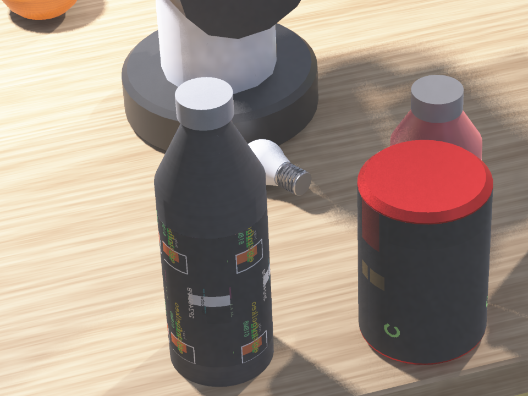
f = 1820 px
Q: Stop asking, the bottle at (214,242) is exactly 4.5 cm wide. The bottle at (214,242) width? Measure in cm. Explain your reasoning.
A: Real size ≈ 4.5 cm, as given
There's nothing to calculate: the width is 4.5 cm.
